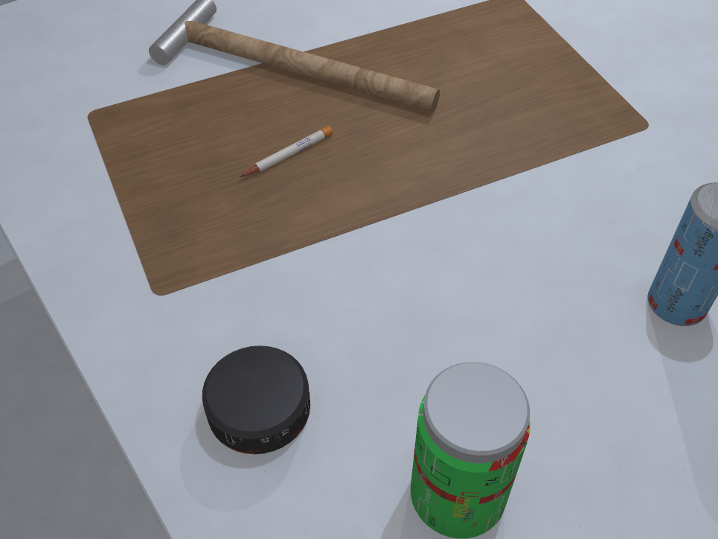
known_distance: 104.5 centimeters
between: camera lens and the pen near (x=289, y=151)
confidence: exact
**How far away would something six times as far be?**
627 centimeters

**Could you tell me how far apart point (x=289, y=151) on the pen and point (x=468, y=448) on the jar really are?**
54.5 centimeters

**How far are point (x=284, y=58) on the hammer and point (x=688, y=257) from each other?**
61.3 centimeters

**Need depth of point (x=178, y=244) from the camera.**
96.2 centimeters

